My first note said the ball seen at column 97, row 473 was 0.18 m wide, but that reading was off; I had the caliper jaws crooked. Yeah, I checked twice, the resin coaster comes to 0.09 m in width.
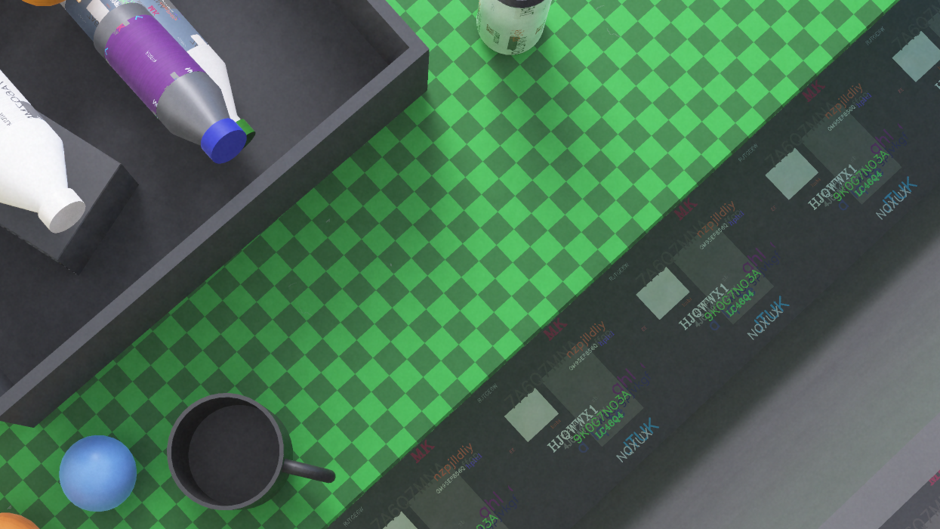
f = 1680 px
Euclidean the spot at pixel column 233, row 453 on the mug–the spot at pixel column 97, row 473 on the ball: 0.11 m
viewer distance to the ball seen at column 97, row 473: 1.22 m
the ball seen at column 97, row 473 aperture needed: 0.06 m
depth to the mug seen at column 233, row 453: 1.27 m
